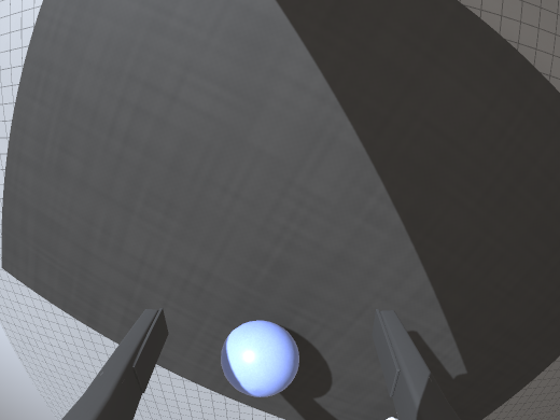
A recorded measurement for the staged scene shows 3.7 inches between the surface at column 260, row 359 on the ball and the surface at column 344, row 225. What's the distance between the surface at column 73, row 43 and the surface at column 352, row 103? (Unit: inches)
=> 6.6 inches
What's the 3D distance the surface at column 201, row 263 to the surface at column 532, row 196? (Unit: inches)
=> 8.5 inches
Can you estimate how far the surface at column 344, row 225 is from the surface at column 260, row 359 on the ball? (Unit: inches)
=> 3.7 inches
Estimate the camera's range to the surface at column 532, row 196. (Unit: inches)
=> 7.2 inches
